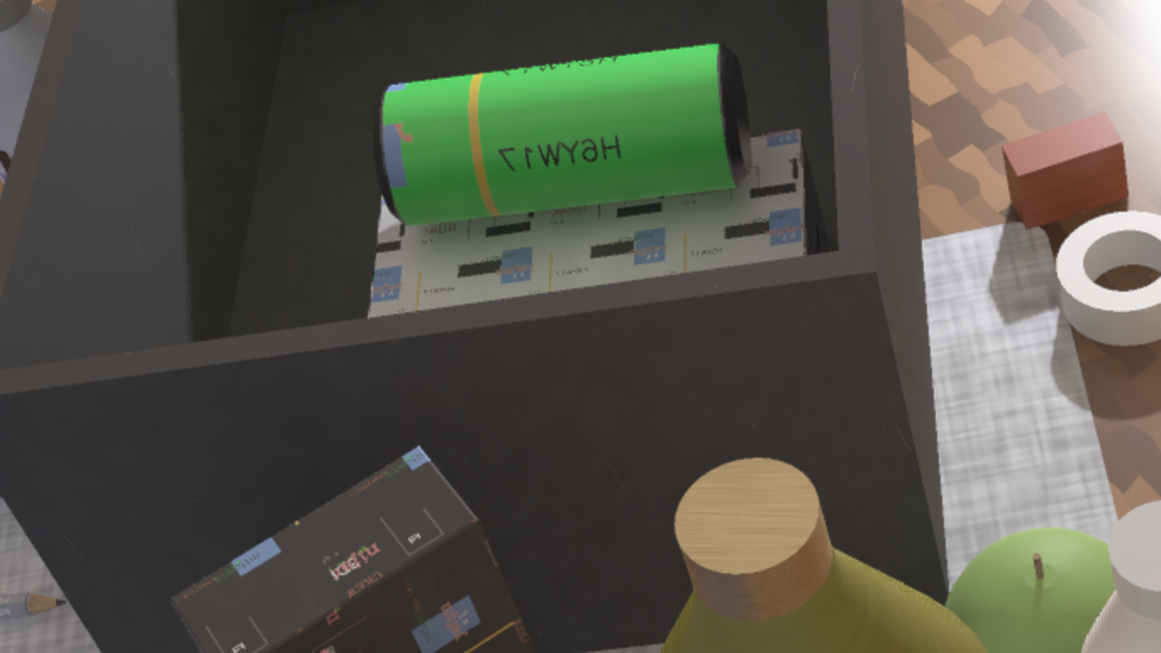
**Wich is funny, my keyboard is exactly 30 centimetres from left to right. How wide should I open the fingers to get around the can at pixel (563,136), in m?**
About 0.052m across.

